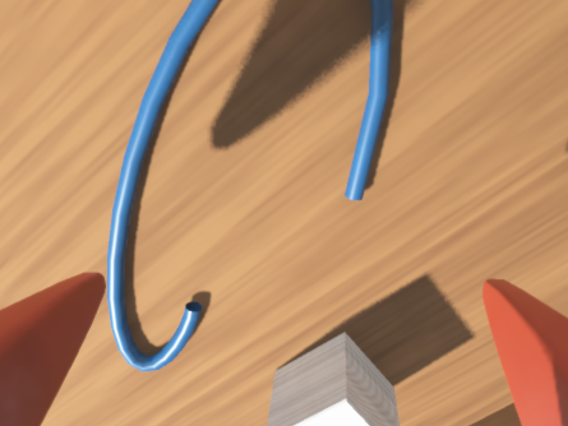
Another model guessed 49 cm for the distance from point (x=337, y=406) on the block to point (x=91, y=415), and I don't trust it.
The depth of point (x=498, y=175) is 16 cm.
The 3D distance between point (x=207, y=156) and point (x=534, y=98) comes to 10.3 cm.
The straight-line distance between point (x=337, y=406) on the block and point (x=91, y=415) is 11.9 cm.
